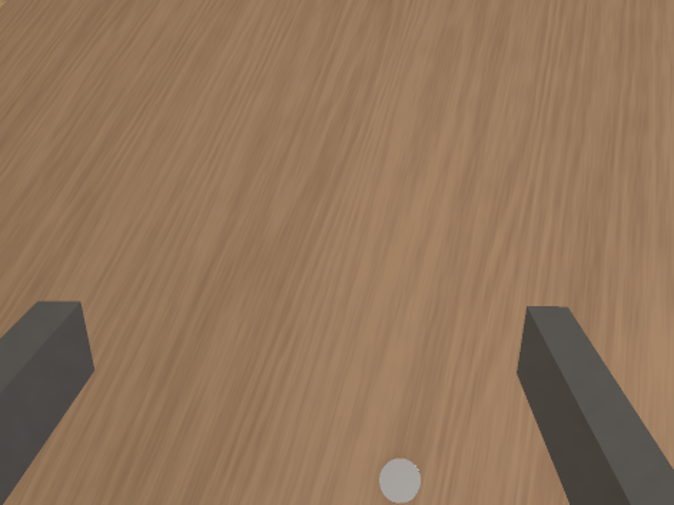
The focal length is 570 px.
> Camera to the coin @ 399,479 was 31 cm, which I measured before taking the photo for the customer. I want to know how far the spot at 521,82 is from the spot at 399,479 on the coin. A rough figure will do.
30 cm.
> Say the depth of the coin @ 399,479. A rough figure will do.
31 cm.
